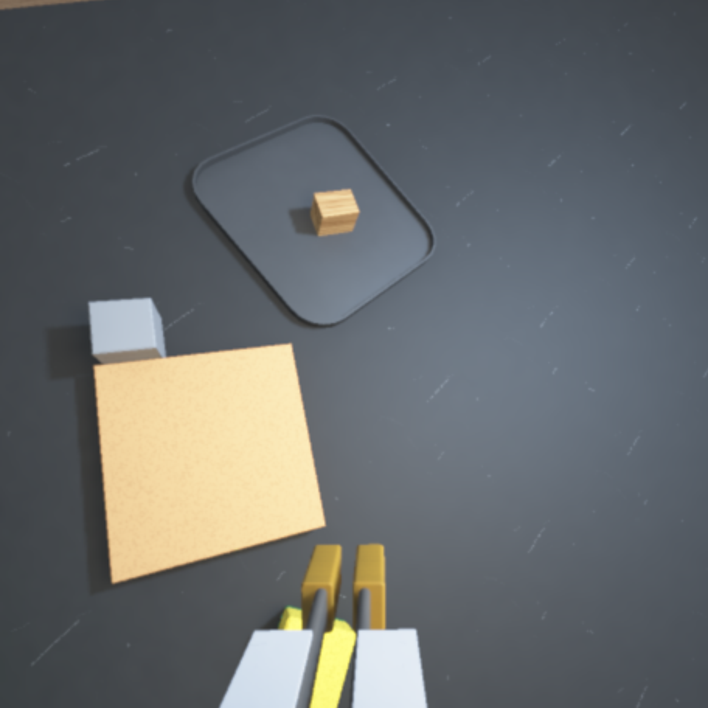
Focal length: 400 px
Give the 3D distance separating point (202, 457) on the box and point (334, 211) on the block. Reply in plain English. That's roughly 27.3 cm.
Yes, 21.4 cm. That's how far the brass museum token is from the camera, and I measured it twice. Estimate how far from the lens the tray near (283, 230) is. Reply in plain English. 45.1 cm, roughly.
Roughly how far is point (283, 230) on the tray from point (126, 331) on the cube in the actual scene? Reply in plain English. Somewhere around 19.3 cm.
